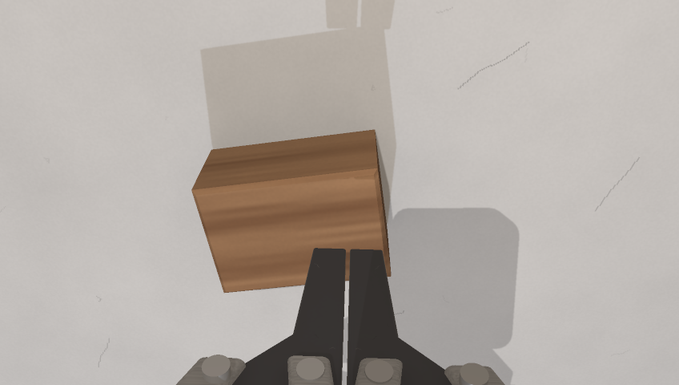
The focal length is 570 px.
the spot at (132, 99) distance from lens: 15 centimeters
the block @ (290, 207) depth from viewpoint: 14 centimeters
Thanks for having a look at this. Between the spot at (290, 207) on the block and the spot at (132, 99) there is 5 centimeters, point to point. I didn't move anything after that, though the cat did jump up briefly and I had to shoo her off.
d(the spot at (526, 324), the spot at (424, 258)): 4 centimeters
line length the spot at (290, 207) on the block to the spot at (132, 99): 5 centimeters
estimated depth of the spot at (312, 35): 13 centimeters
